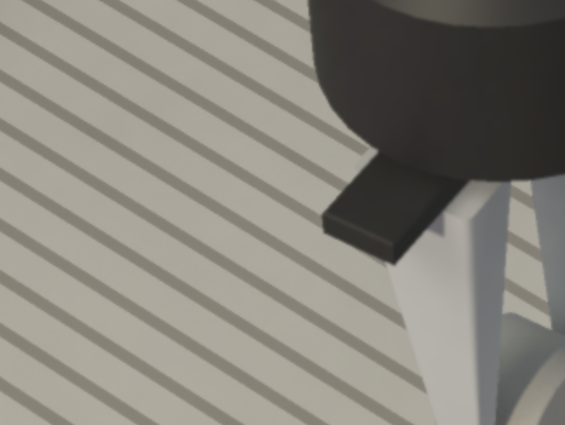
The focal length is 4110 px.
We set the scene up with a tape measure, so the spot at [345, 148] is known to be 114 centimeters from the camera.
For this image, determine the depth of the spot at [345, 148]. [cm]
114 cm

